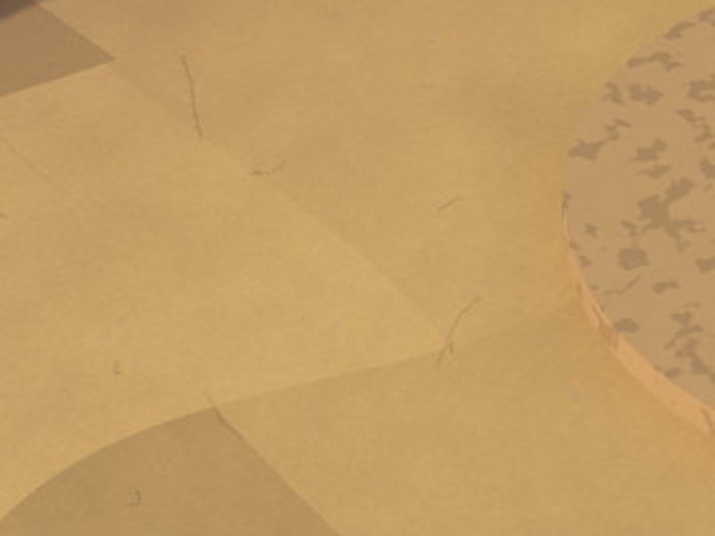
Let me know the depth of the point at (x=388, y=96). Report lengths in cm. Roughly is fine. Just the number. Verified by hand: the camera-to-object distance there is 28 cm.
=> 28
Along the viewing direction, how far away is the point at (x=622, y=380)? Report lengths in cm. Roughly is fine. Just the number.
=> 24
